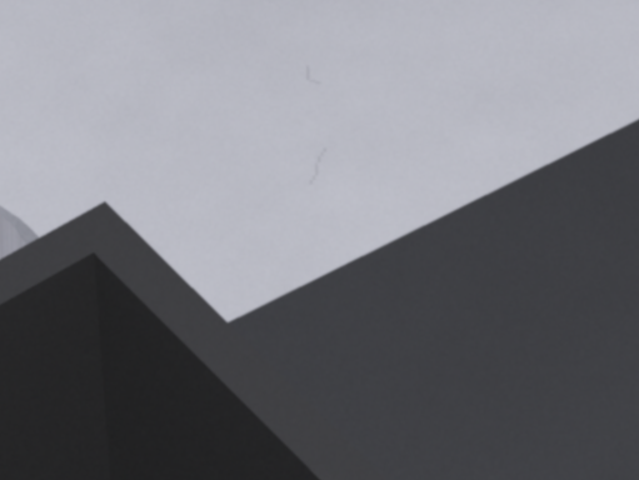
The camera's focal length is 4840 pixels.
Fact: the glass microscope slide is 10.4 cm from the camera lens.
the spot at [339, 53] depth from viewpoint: 101.9 cm
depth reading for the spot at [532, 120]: 100.5 cm
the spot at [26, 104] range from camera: 101 cm
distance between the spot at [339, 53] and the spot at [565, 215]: 10.4 cm
